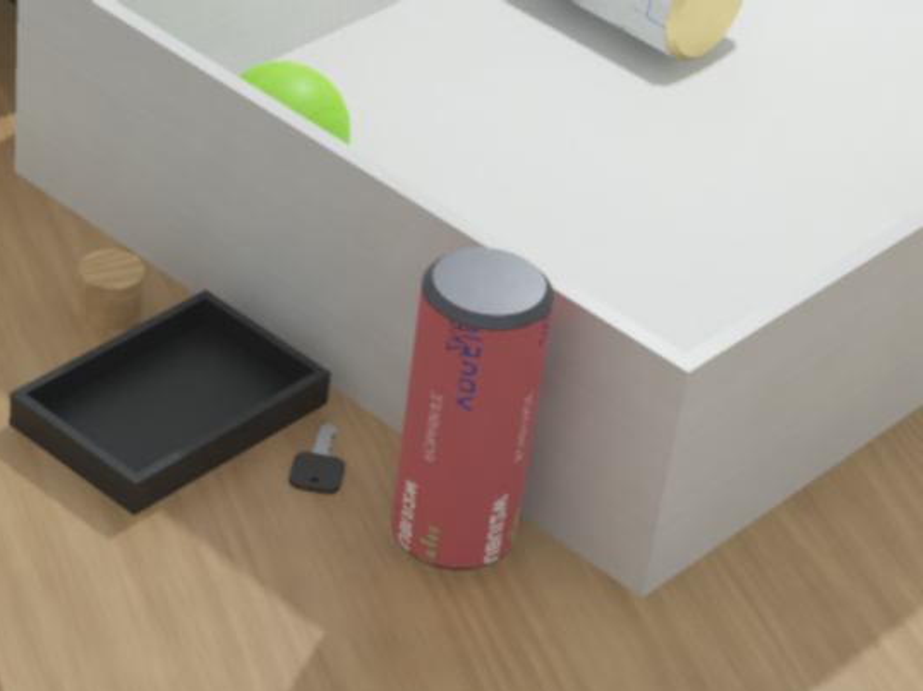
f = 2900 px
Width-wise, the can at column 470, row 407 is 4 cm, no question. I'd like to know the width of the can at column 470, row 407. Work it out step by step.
True size ≈ 4.0 cm, as given
No estimate is needed, so the answer is 4.0 cm.
